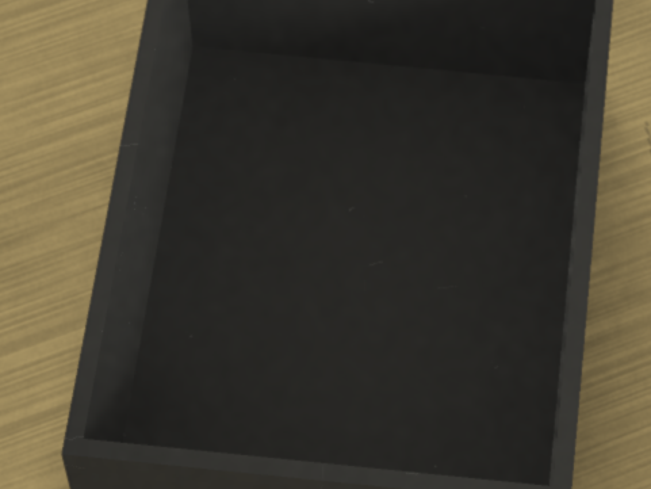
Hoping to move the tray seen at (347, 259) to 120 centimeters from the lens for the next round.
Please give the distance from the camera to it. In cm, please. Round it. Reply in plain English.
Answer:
The tray seen at (347, 259) sits 55 centimeters from the camera.
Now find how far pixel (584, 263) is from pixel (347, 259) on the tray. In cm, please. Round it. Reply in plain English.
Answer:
From pixel (347, 259) on the tray to pixel (584, 263) it is 7 centimeters.
